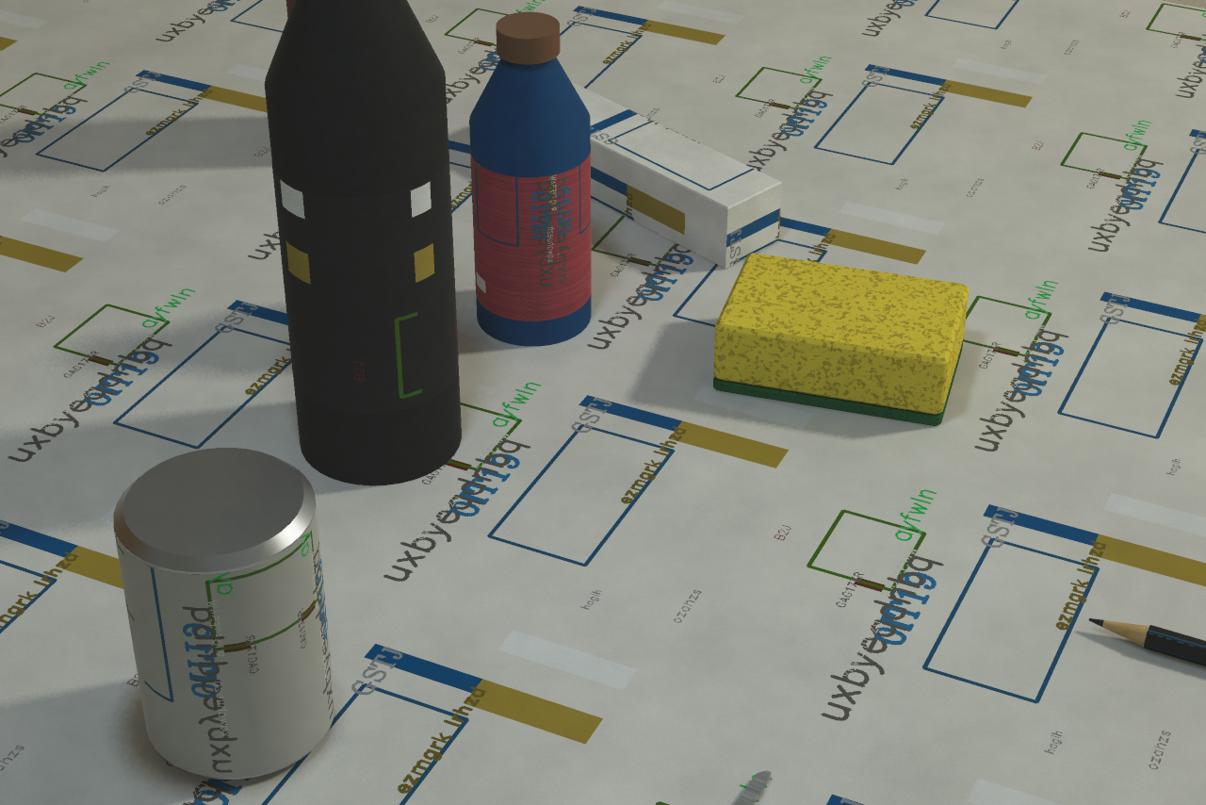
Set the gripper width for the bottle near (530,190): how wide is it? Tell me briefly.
About 0.057 m.
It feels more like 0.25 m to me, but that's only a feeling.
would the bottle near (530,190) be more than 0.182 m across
no
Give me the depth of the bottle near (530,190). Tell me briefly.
Estimated at 1.028 m.
